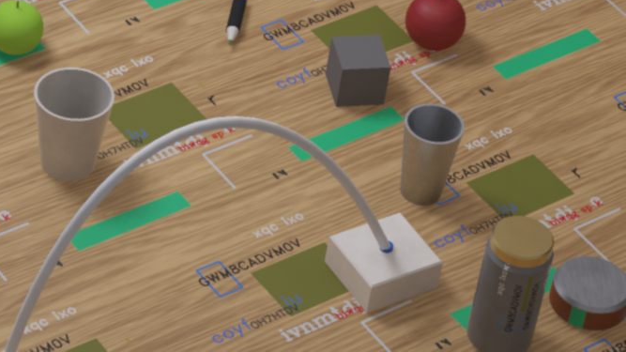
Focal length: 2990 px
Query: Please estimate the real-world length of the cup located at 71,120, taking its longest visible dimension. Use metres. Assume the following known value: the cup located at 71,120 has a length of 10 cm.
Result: 0.1 m
